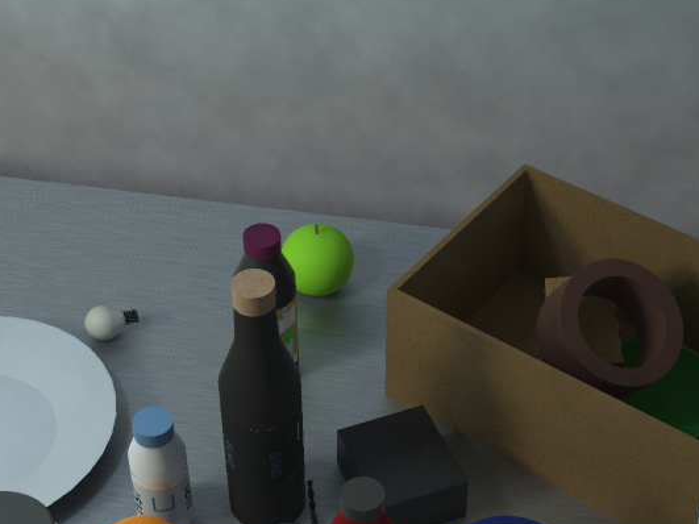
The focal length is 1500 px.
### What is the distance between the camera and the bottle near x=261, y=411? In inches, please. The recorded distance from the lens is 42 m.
It looks closer to 41.7 inches, so I'd double-check that 42 m.

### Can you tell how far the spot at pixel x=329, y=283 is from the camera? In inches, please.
Close to 51.9 inches.

